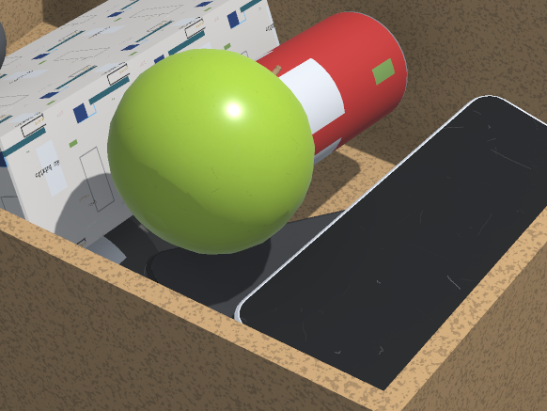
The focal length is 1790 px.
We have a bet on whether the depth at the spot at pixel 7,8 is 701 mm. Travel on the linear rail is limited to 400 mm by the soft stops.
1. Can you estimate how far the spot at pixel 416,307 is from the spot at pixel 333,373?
Close to 151 mm.
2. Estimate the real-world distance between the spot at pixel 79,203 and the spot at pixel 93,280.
I'd say 156 mm.
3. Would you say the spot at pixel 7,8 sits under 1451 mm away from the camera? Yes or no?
yes
